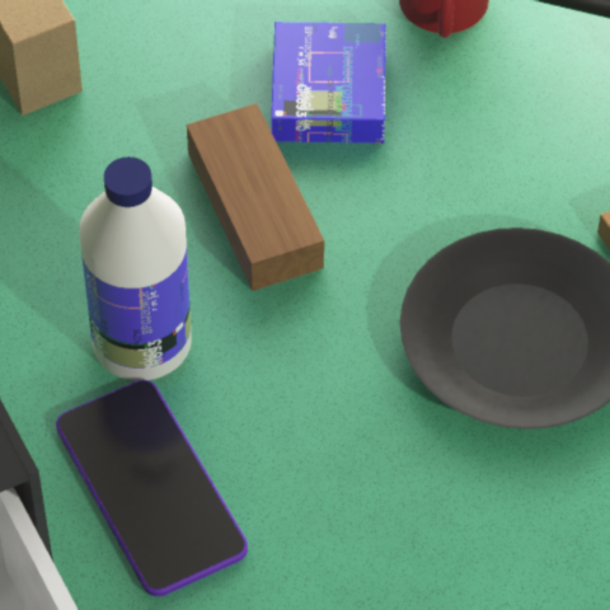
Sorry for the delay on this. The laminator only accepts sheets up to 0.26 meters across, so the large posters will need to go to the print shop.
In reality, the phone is 0.07 meters wide.
